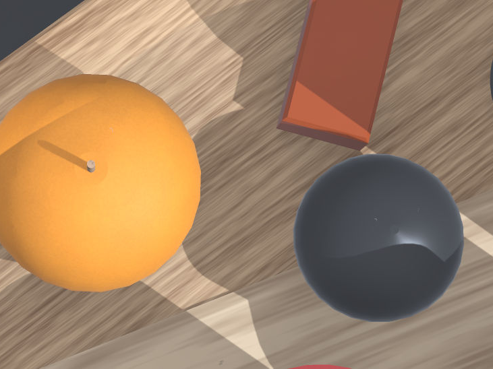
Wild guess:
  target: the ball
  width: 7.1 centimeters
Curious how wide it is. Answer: 5.5 centimeters
